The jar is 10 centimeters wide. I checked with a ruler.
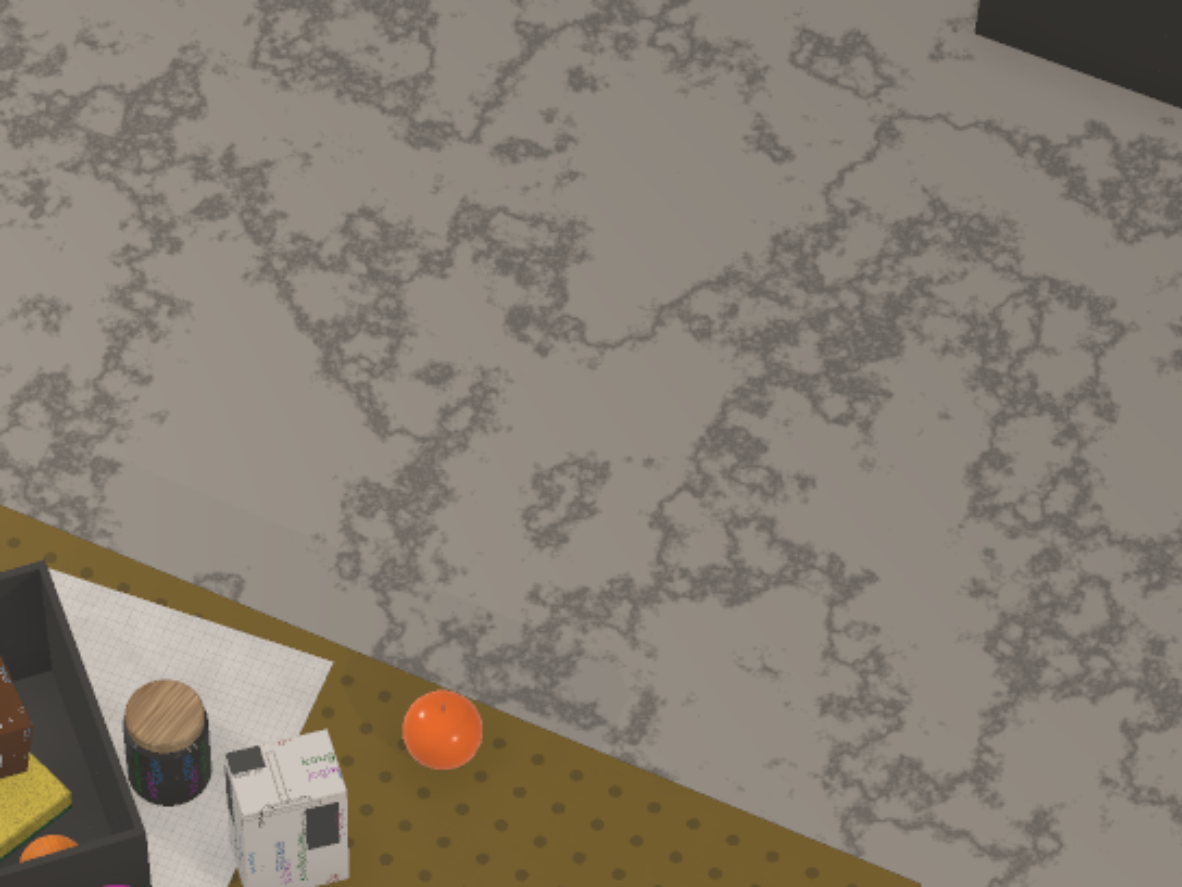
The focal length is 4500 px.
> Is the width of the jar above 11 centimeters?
No
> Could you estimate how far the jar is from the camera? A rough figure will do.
529 centimeters
